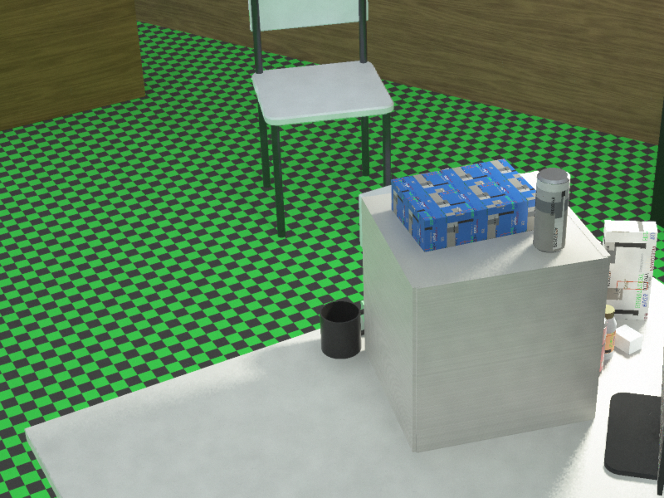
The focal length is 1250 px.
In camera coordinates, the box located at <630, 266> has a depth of 2.4 m.
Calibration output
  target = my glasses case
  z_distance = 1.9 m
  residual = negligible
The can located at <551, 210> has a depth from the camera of 2 m.
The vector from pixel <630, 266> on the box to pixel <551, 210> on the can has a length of 0.5 m.
